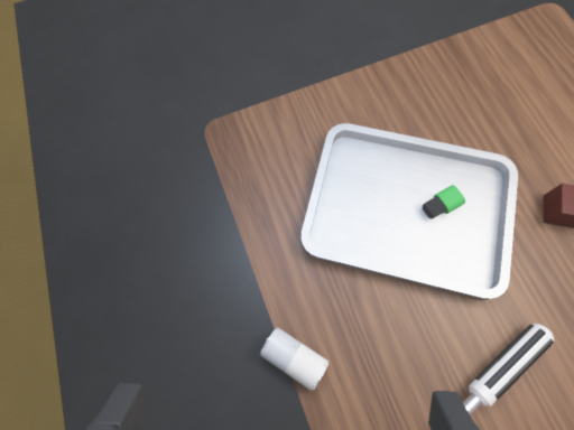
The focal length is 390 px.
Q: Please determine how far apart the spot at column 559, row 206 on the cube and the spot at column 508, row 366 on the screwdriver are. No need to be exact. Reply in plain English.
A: roughly 14 cm
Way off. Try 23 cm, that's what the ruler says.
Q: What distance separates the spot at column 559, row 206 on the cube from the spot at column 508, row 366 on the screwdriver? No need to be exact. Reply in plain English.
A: It comes to 23 cm.
